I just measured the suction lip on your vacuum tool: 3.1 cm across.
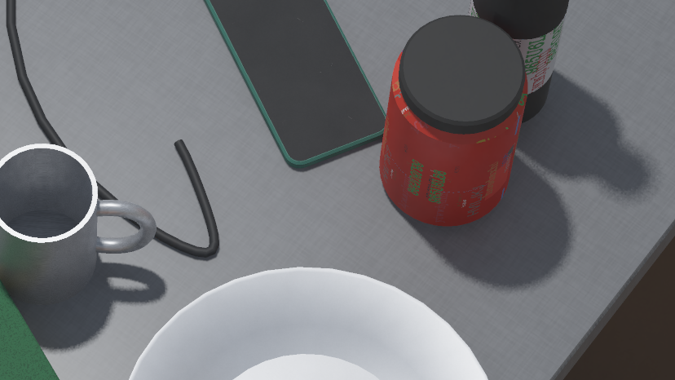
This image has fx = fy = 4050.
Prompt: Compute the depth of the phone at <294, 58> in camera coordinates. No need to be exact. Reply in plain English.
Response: 261 cm or so.

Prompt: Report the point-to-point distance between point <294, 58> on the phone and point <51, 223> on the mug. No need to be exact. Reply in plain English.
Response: Close to 20 cm.

